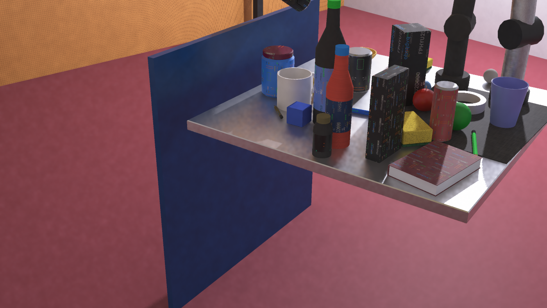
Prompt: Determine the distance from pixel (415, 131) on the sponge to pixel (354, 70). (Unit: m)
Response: around 0.34 meters

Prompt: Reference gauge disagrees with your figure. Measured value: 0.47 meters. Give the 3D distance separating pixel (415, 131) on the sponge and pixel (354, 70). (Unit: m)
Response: 0.47 meters

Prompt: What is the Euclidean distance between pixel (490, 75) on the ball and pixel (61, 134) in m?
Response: around 2.78 meters

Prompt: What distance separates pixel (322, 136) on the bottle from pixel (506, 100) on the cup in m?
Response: around 0.65 meters

